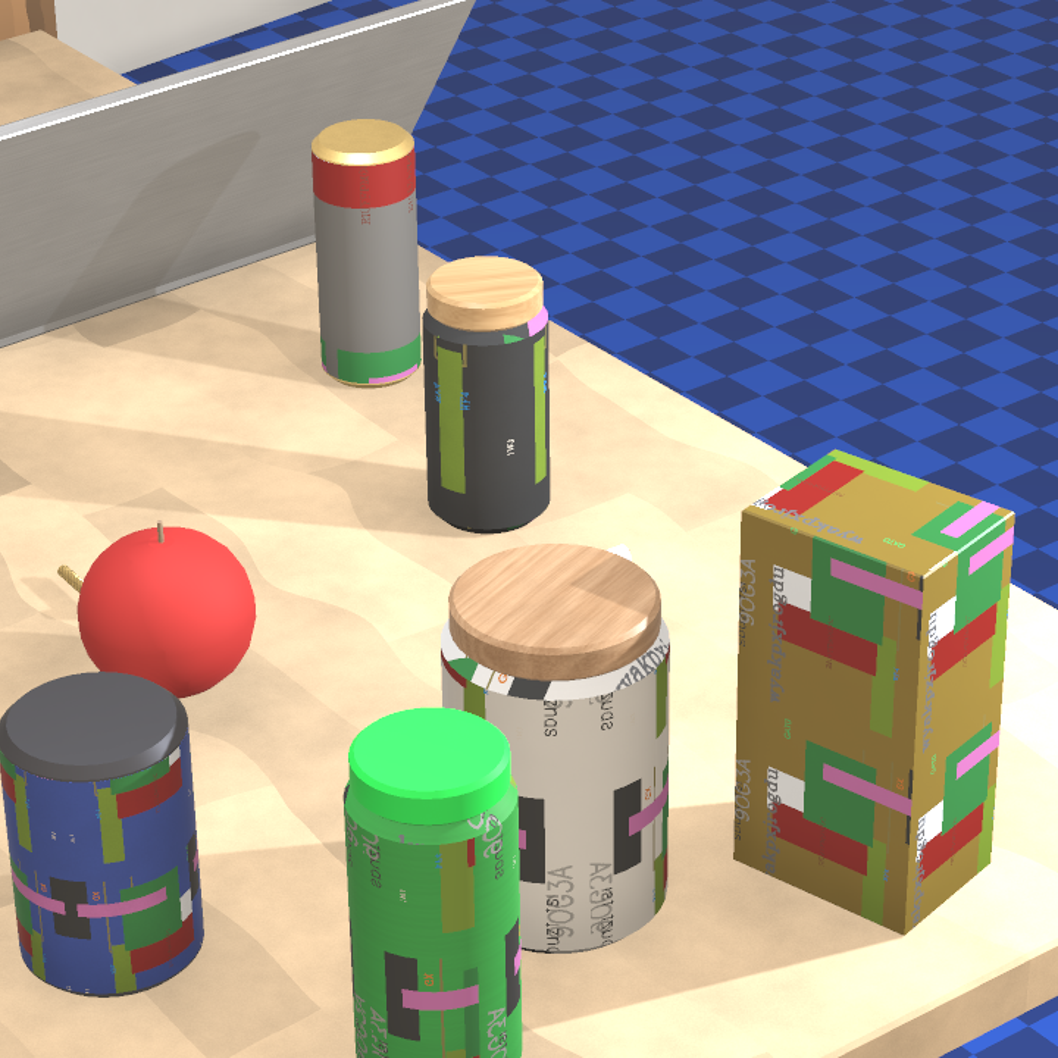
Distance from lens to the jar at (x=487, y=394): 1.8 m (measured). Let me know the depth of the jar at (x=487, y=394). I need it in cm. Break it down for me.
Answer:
Distance from the camera ≈ 180.0 cm (your figure)
Answer: 180.0 cm
